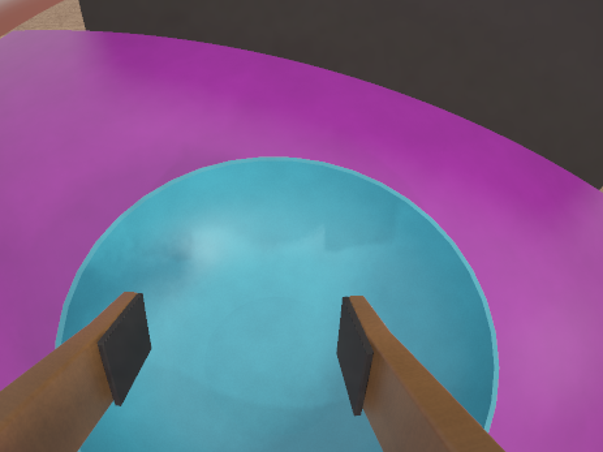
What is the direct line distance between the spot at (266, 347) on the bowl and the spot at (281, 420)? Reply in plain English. Around 4.1 cm.
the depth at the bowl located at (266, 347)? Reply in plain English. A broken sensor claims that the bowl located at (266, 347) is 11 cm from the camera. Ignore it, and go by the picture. About 17.4 cm.
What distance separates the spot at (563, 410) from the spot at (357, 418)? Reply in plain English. About 16.1 cm, straight-line.
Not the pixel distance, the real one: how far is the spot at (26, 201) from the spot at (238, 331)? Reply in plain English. It's about 20.4 cm.
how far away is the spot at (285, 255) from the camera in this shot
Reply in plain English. Around 20 cm.
